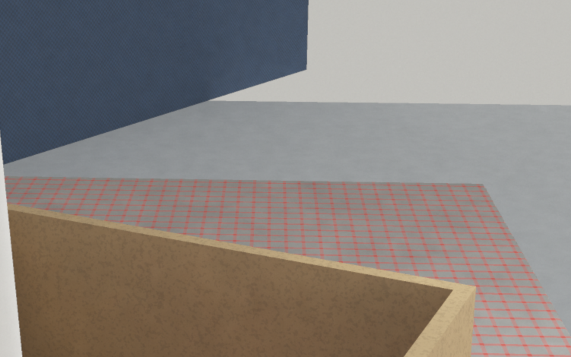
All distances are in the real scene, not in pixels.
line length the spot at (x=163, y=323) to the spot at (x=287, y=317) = 109 mm
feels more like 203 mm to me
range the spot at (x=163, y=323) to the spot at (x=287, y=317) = 109 mm
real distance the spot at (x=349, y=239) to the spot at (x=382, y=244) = 40 mm
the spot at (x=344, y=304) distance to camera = 819 mm
